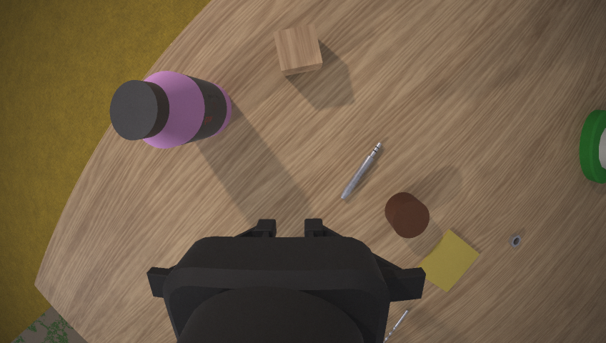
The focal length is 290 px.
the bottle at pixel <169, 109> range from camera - 0.137 m
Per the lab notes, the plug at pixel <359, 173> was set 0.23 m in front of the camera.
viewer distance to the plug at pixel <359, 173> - 0.23 m
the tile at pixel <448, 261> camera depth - 0.251 m
